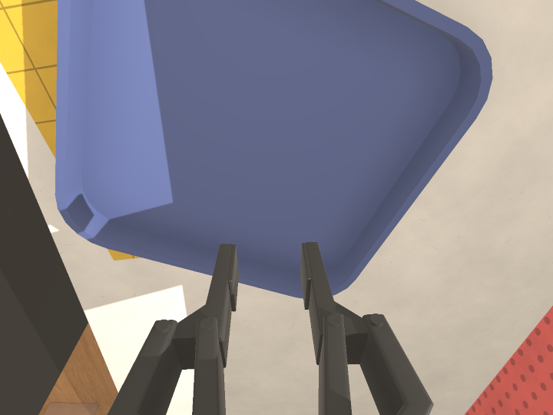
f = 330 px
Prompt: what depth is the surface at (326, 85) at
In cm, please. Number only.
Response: 25

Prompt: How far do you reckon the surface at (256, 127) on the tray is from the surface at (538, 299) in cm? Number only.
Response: 39

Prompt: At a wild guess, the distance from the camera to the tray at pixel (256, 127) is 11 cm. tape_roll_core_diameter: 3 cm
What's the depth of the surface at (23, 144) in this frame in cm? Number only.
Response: 28

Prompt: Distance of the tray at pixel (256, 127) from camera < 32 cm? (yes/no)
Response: yes

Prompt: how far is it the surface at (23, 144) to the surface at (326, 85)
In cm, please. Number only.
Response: 25

